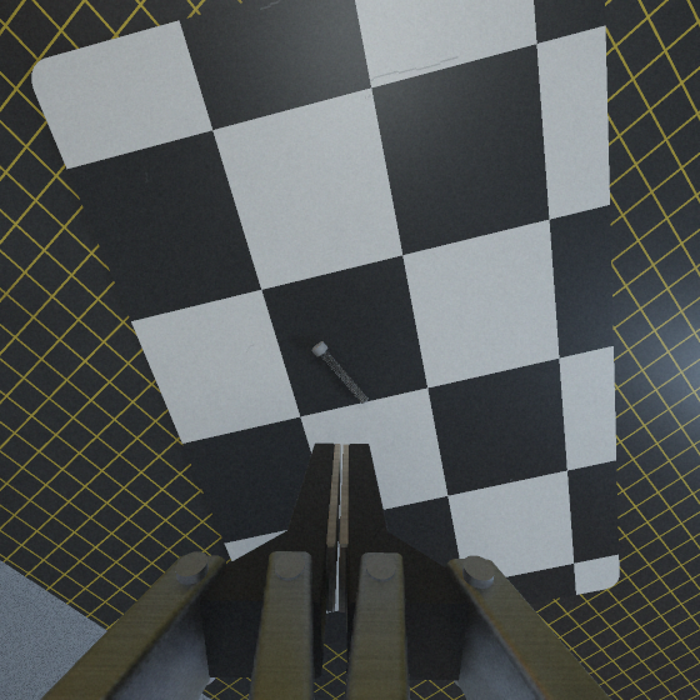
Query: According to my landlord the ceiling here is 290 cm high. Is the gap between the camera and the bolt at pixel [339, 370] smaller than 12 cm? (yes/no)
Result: No
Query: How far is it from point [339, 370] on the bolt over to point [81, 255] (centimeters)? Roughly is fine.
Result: 11 cm
